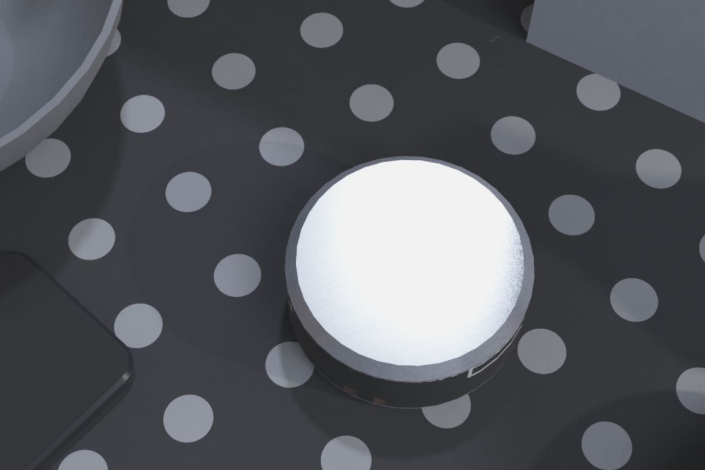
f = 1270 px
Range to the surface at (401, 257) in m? 0.429 meters
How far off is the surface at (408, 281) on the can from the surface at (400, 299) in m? 0.007 meters
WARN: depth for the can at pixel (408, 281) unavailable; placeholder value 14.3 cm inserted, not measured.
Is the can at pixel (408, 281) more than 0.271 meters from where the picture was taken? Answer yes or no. yes
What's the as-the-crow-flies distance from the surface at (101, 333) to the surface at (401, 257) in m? 0.109 meters
